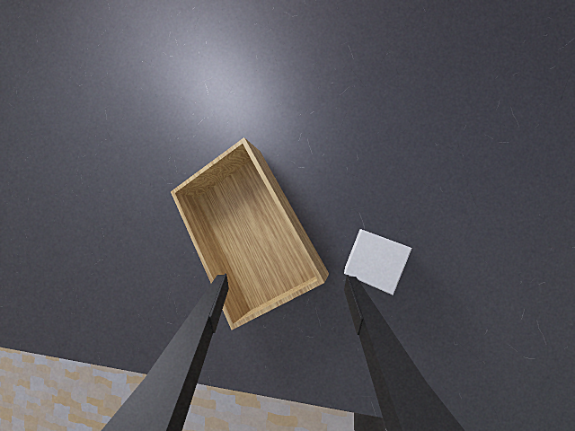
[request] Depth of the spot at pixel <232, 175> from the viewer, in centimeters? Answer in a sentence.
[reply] It's about 31.3 cm away.
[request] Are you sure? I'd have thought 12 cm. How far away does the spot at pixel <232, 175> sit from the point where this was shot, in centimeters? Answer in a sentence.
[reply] It's about 31.3 cm away.
